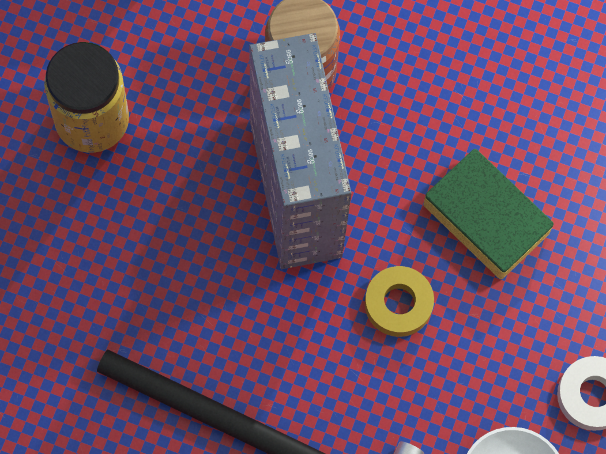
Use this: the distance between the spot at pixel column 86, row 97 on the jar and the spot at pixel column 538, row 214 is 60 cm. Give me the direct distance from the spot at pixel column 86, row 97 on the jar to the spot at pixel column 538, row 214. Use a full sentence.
The vector from the spot at pixel column 86, row 97 on the jar to the spot at pixel column 538, row 214 has a length of 60 cm.
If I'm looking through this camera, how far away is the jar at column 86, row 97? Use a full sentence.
Measured from the camera, the jar at column 86, row 97 is 252 cm away.
